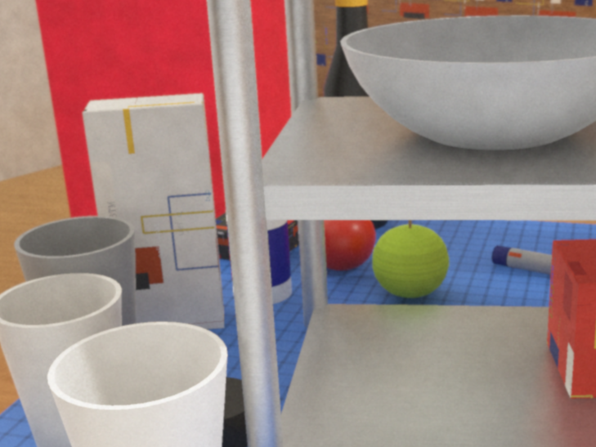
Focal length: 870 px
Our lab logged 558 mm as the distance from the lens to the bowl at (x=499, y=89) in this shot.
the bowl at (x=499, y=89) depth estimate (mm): 558
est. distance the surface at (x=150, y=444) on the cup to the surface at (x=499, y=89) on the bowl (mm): 321
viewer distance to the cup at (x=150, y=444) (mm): 557
